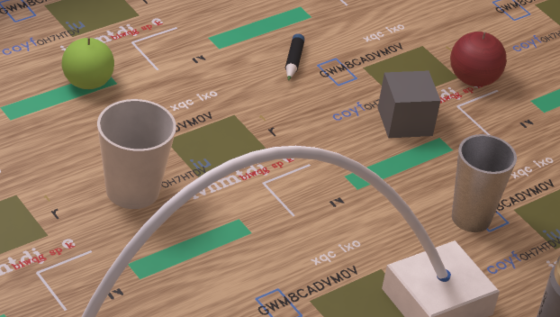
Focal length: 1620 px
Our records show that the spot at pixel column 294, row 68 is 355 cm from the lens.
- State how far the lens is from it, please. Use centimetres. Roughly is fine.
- Based on your figure, 355 cm.
